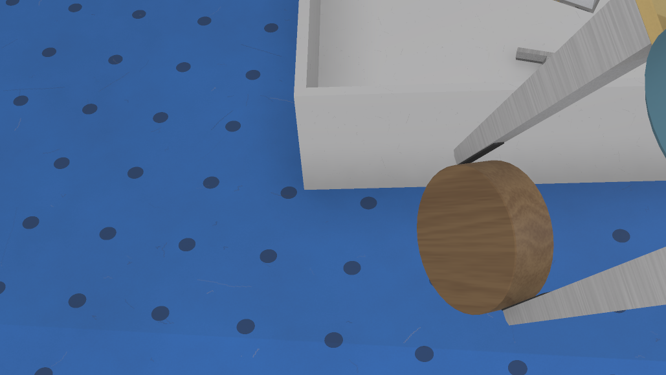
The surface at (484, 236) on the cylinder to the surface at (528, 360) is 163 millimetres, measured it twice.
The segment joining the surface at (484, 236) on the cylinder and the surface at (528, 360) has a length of 163 millimetres.
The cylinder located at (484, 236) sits 506 millimetres from the camera.
